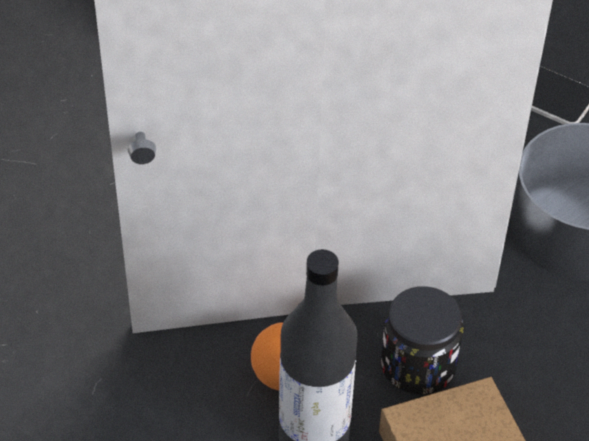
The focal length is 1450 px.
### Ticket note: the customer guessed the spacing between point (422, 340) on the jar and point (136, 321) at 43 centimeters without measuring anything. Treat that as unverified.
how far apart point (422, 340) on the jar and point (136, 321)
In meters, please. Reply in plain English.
The direct distance between point (422, 340) on the jar and point (136, 321) works out to 0.33 m.

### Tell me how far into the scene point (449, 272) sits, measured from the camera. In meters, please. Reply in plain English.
Seen from the camera, point (449, 272) lies at a depth of 1.66 m.

